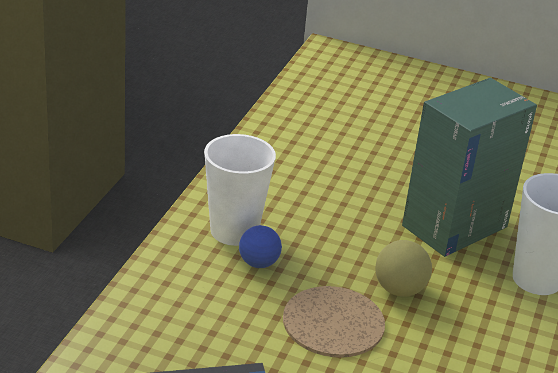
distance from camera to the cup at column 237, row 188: 113 cm.
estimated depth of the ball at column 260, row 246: 112 cm.
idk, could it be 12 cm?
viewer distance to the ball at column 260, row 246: 112 cm.
